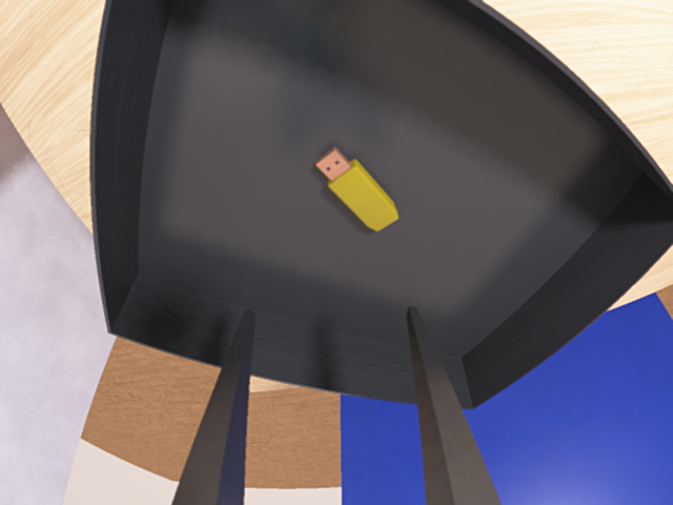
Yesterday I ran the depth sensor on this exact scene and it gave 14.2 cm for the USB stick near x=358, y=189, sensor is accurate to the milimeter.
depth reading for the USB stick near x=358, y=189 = 14.2 cm
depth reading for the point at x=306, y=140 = 13.5 cm
